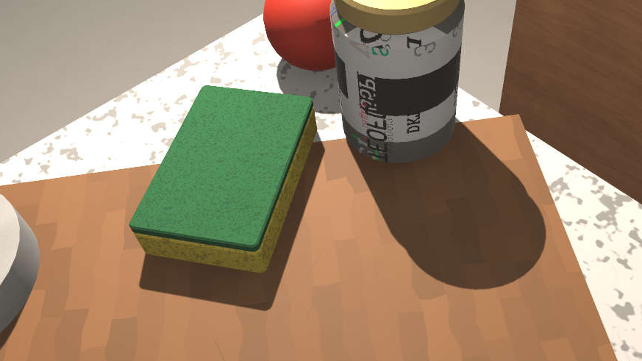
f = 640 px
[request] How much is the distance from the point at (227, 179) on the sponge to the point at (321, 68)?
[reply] 11.7 cm
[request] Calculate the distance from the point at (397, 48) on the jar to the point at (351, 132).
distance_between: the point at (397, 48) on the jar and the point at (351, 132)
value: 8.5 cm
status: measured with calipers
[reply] 8.5 cm
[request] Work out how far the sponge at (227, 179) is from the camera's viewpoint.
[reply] 38.4 cm
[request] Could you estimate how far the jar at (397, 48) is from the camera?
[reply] 33.8 cm
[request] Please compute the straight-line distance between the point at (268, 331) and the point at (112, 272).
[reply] 10.6 cm
